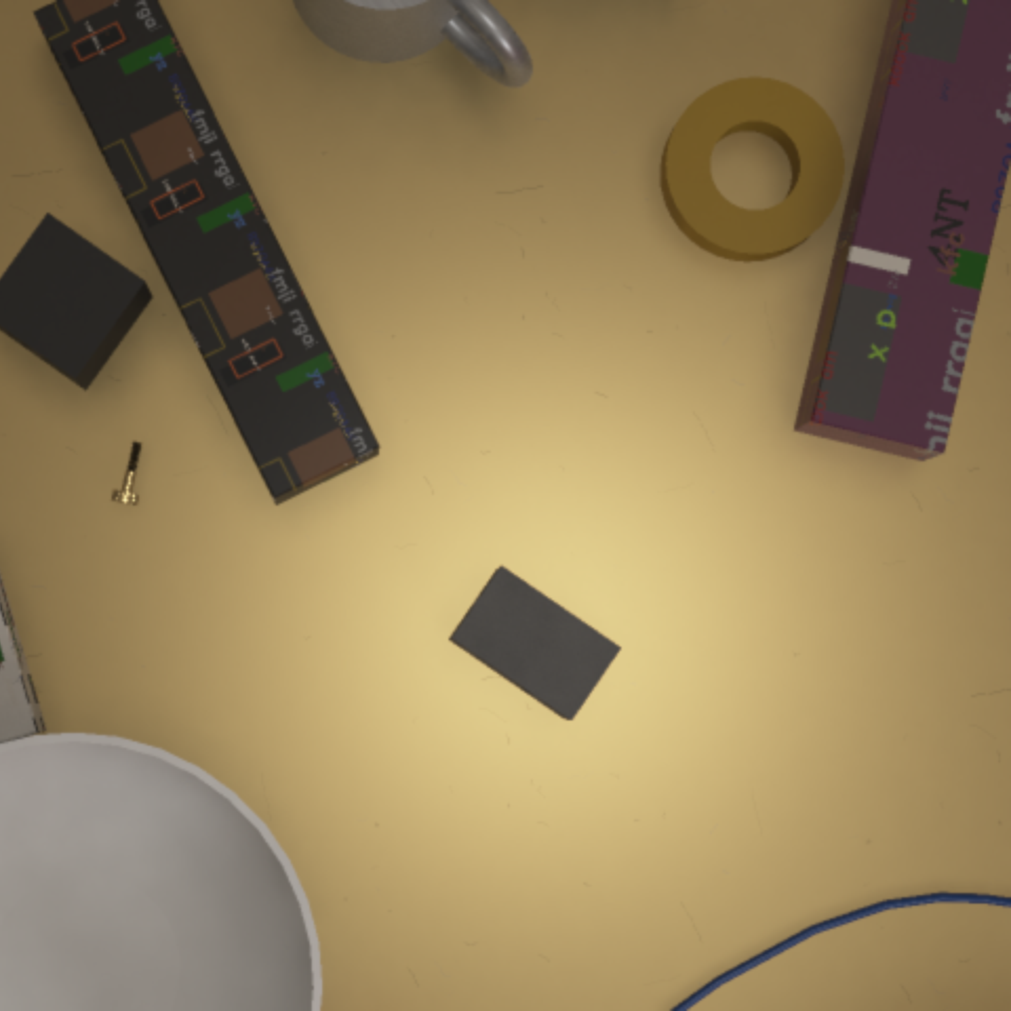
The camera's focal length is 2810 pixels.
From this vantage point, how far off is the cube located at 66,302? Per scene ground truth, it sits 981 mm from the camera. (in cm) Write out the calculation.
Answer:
Distance from the camera ≈ 98.1 cm, as given
Answer: 98.1 cm
